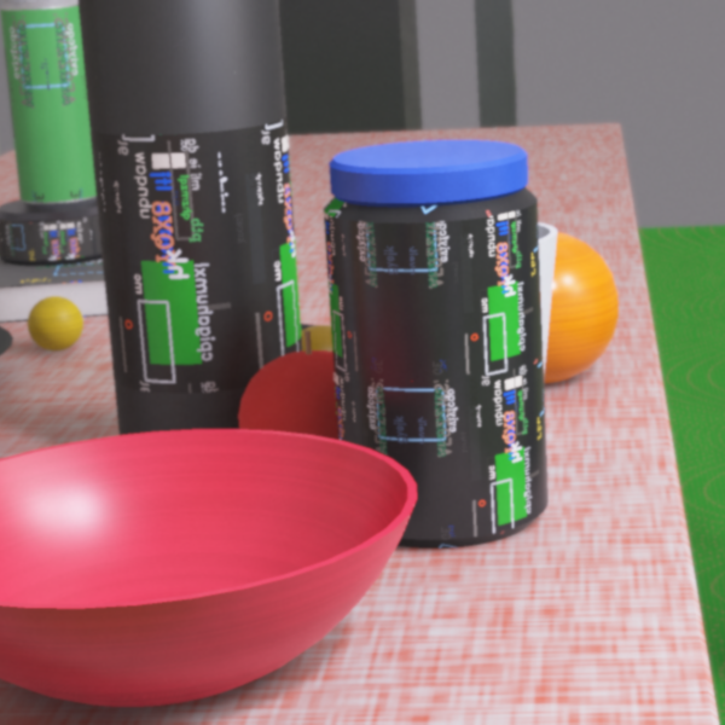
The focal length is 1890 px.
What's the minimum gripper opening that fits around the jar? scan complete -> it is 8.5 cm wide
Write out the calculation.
Real size: about 8.5 cm (your figure)
Answer: 8.5 cm
